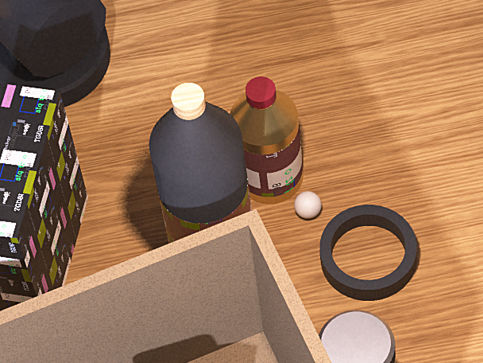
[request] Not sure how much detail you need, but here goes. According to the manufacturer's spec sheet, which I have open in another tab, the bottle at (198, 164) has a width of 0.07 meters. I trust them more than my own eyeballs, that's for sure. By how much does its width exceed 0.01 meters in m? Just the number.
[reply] 0.06
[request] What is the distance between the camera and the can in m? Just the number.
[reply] 1.63
